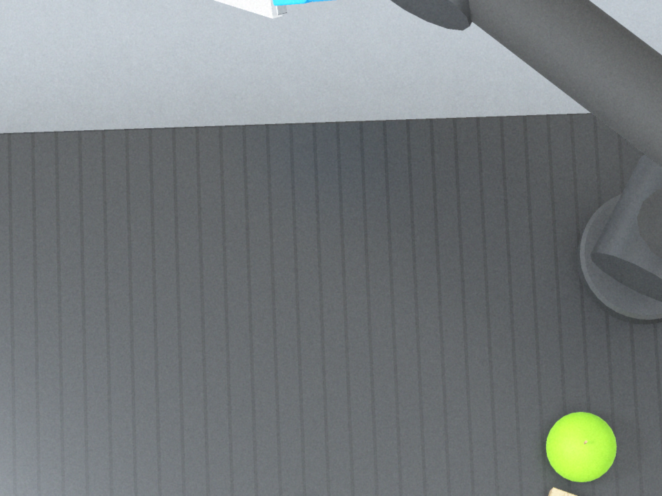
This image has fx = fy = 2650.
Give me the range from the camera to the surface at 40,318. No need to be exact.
2.6 m, roughly.
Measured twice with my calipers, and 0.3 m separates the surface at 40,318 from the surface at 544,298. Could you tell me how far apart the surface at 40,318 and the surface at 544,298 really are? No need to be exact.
No need to estimate: it's 0.3 m.
